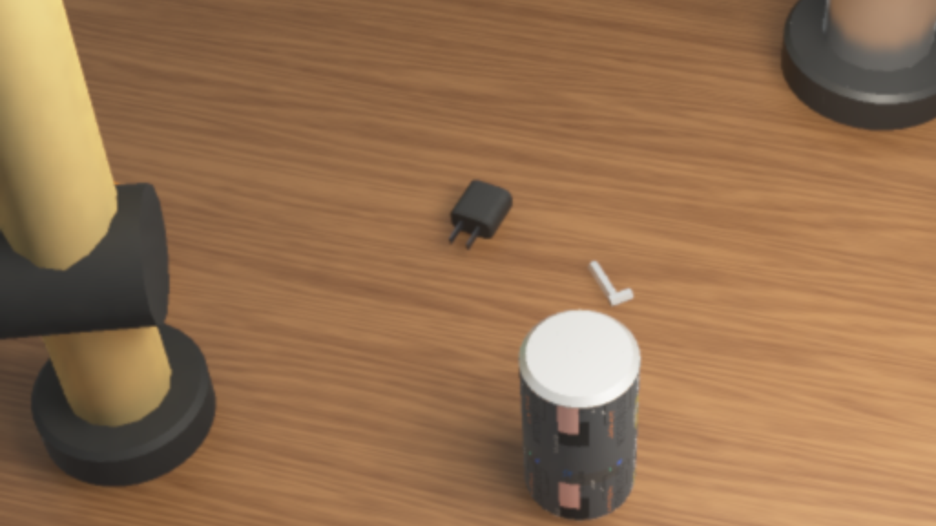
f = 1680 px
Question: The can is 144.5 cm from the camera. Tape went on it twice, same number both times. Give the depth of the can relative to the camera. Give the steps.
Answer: Distance from the camera ≈ 144.5 cm (from the question)
Answer: 144.5 cm
